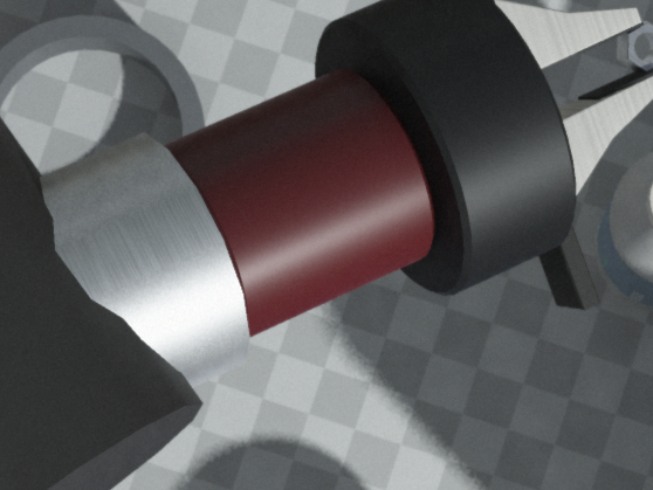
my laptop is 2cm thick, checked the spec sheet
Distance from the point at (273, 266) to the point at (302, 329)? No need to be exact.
40cm
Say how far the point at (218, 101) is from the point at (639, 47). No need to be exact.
Straight line: 17cm.
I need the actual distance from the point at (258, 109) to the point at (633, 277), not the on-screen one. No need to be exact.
~35cm
